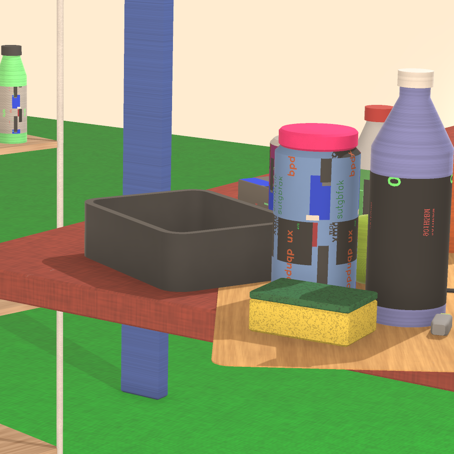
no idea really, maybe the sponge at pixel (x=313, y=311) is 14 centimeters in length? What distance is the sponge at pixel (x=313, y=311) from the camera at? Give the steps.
True size ≈ 10.6 cm
Endpoints: (249, 302), (376, 321)
Apparent size = √((376 − 249)² + (321 − 302)²) = 128 px
Focal length ≈ 1680 px
Depth = focal length × true size ÷ apparent size = 1680 × 10.6 ÷ 128 = 139.1 cm
